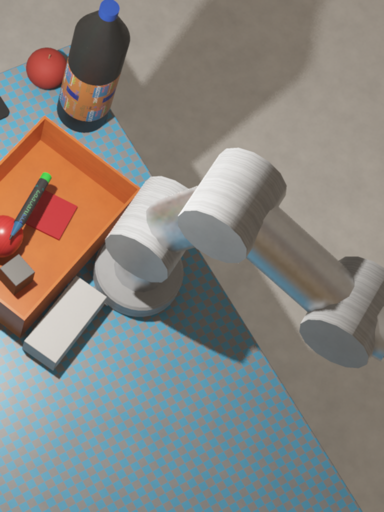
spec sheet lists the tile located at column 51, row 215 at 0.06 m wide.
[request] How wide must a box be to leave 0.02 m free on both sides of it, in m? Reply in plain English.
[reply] That comes to 0.1 m.
